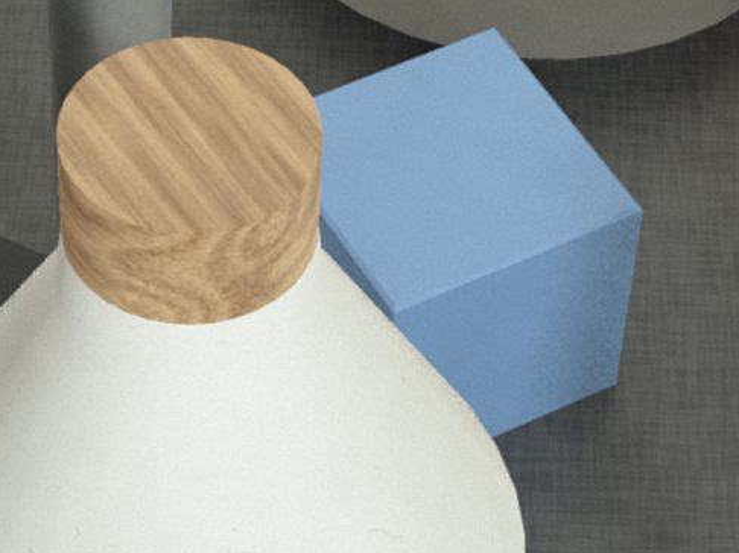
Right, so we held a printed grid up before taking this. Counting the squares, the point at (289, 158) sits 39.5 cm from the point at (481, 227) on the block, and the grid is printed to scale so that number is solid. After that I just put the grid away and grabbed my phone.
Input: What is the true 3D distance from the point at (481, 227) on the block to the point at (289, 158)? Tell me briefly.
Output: 39.5 cm
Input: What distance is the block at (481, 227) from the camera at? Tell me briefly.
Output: Depth: 85 cm.
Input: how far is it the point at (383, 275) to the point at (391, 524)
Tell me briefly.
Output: 34.5 cm
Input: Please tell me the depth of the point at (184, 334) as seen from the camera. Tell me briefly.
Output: 46.4 cm from the camera.
